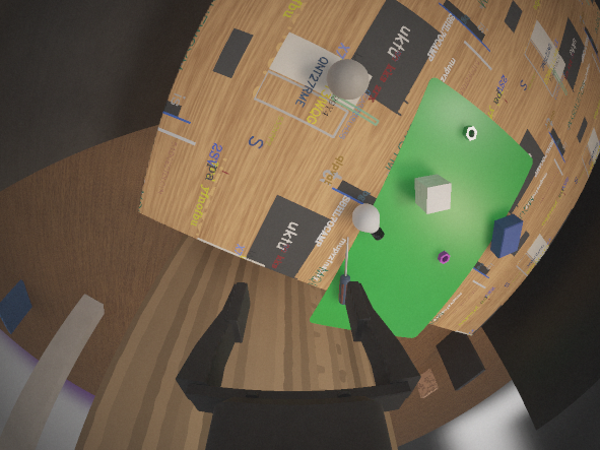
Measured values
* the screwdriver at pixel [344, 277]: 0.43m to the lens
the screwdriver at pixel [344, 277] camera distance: 0.43m
